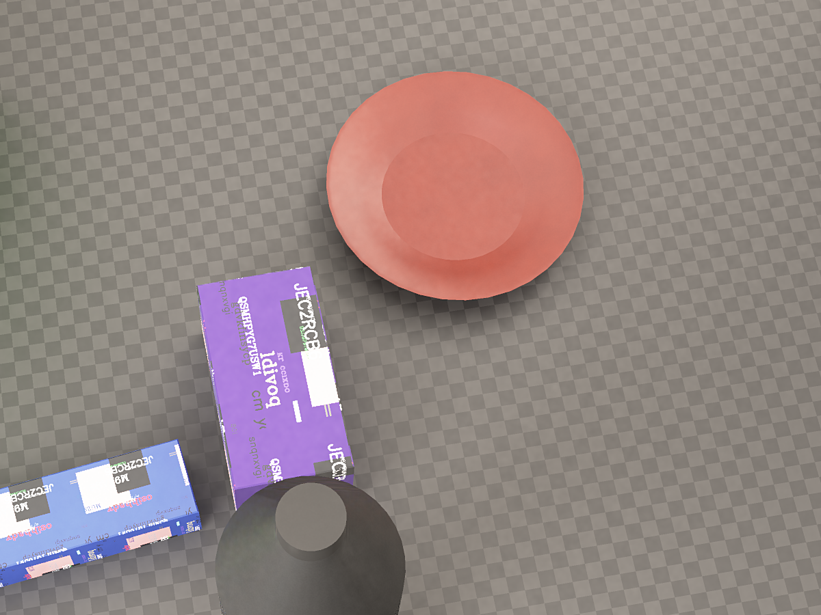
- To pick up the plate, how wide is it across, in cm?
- approx. 16.6 centimeters
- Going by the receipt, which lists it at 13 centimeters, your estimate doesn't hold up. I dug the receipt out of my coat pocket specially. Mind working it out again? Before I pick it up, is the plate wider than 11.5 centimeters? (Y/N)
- Y
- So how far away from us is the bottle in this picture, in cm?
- approx. 57.4 centimeters
